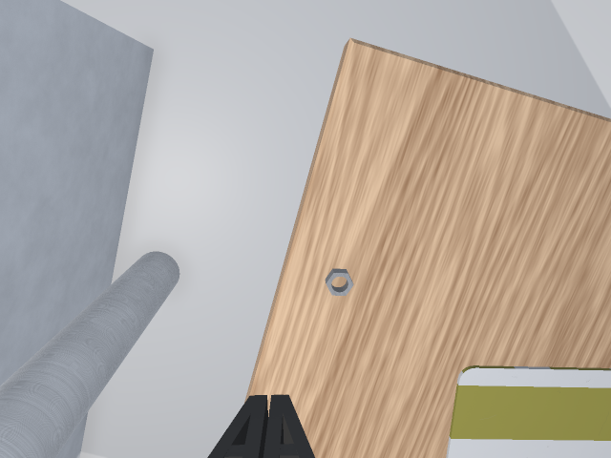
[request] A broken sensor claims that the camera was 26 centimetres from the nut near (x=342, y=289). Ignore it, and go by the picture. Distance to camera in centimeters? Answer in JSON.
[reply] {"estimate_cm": 22.8}
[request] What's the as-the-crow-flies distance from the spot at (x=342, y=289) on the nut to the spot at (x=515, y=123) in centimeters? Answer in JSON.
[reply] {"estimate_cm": 12.2}
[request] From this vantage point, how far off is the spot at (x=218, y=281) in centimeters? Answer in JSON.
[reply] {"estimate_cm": 88.2}
